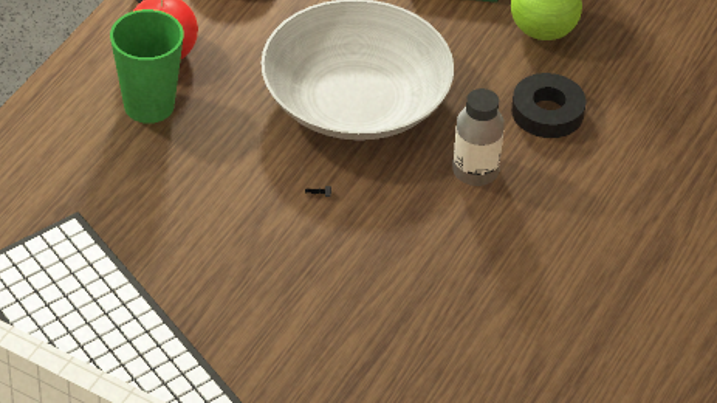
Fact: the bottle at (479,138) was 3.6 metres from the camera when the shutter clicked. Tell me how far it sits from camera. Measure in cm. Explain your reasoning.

Distance from the camera: about 360.0 cm (your figure)
So the depth is 360.0 cm.
